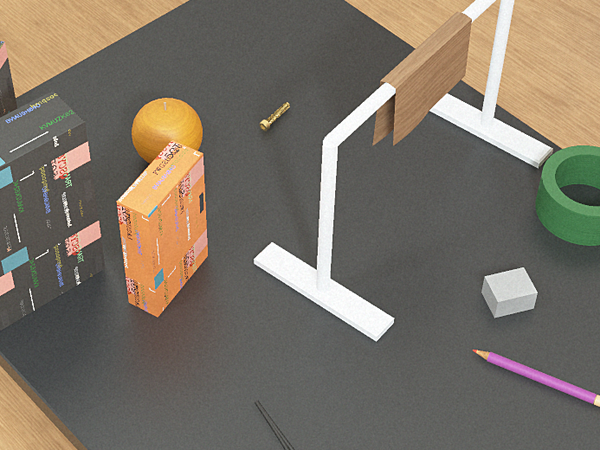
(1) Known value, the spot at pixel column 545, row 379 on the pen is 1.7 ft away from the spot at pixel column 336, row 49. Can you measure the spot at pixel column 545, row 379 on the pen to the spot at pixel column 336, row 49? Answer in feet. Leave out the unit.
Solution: 1.7
